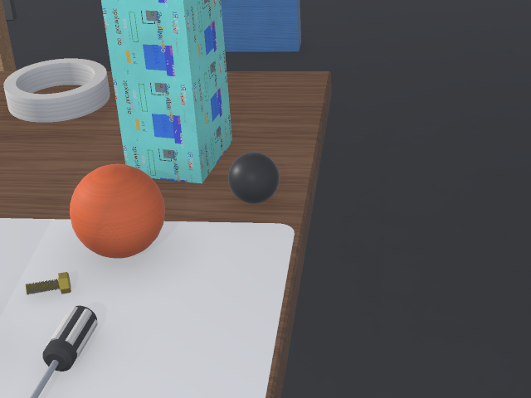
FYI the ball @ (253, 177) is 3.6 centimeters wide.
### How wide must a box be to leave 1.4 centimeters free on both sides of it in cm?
6.4 centimeters

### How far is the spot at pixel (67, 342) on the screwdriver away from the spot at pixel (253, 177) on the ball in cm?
19.2 centimeters

